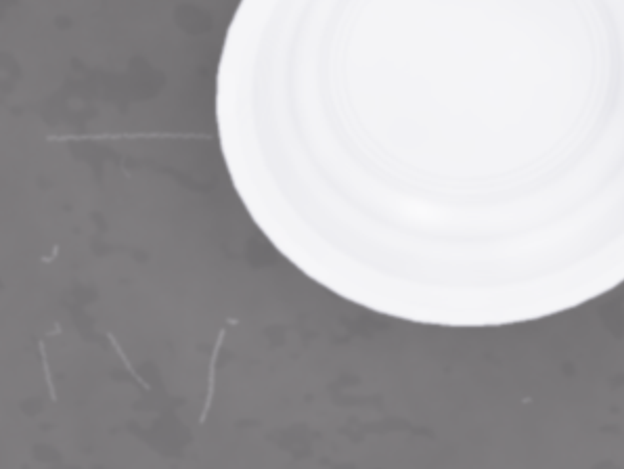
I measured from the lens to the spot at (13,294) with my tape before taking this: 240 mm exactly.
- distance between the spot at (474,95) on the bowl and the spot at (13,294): 102 mm
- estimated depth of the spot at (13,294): 240 mm
